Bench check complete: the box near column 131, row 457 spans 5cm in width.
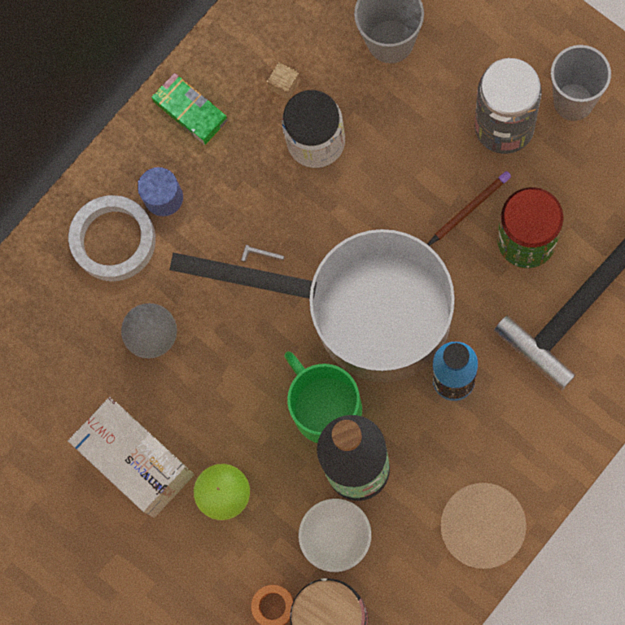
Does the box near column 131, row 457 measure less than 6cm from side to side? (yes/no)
yes
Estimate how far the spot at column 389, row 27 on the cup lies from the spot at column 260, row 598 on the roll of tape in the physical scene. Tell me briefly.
Straight line: 53cm.
